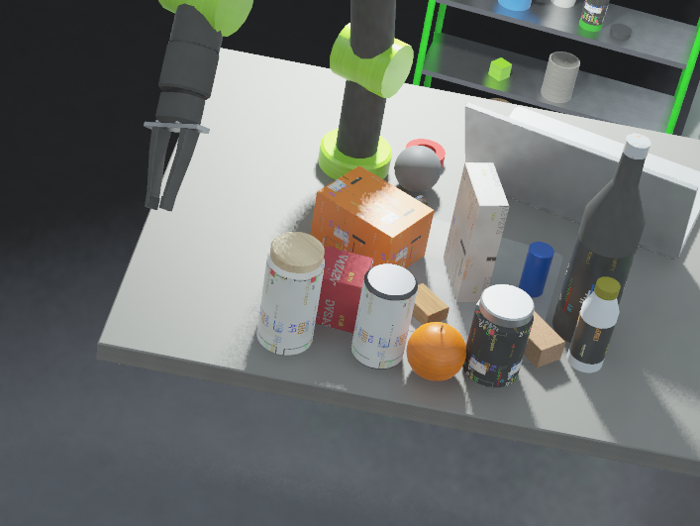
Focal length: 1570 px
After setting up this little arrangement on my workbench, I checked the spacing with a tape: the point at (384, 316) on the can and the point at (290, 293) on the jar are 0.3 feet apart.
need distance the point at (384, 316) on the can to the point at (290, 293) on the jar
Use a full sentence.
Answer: As the crow flies, the point at (384, 316) on the can to the point at (290, 293) on the jar is 0.3 feet.
